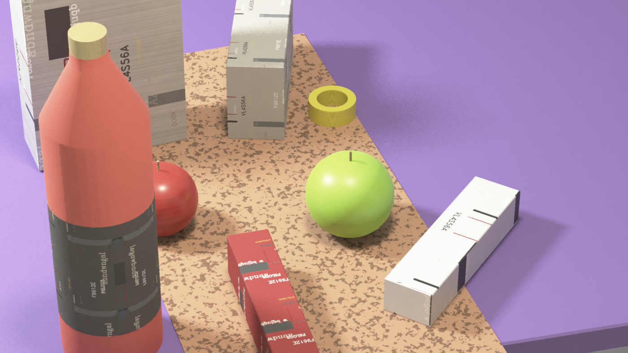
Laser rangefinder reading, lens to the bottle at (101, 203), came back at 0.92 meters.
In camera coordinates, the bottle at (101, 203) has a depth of 0.92 meters.
